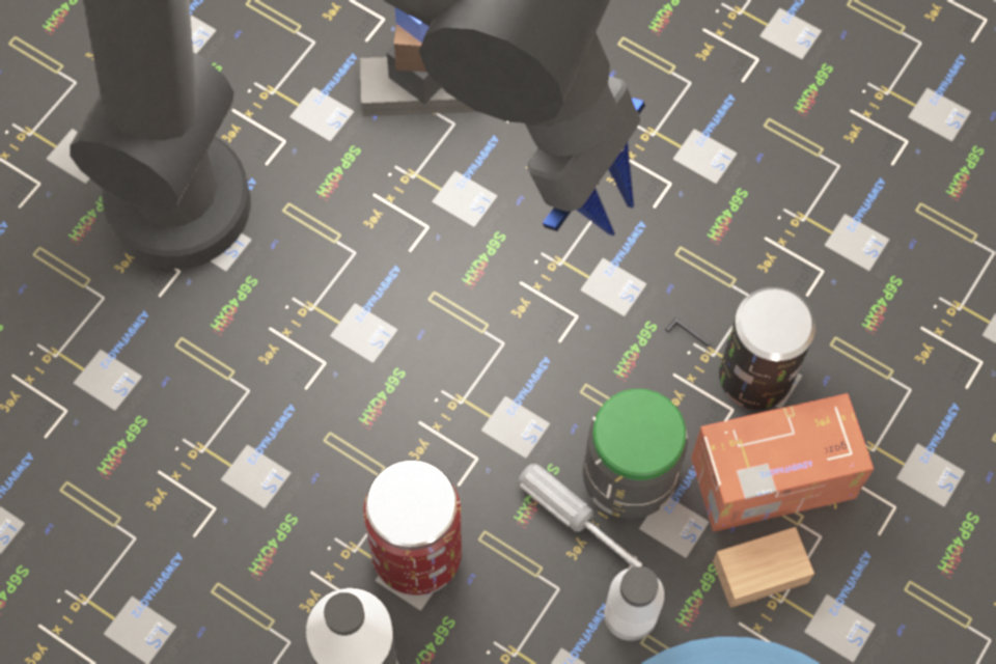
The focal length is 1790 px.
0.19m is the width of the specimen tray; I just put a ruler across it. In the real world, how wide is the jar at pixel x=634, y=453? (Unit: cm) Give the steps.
Distance ≈ 145.6 cm
Edge pixels: (586, 444), (682, 463)
Apparent size = √((682 − 586)² + (463 − 444)²) = 98 px
Actual size = distance × apparent size ÷ focal length = 145.6 × 98 ÷ 1790 = 8.0 cm
